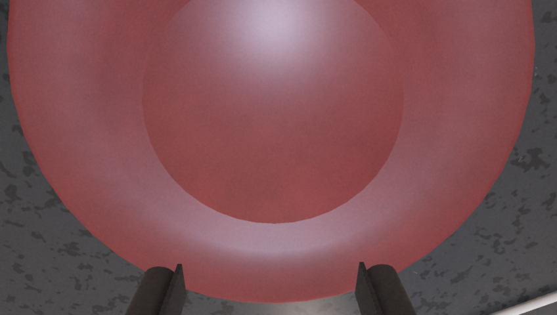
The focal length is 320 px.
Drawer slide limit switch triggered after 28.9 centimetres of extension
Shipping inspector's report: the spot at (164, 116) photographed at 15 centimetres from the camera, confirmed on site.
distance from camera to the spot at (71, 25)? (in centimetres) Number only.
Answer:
12.3
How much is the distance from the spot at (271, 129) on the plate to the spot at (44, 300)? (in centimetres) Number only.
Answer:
19.4
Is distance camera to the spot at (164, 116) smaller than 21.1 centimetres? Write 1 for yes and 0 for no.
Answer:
1
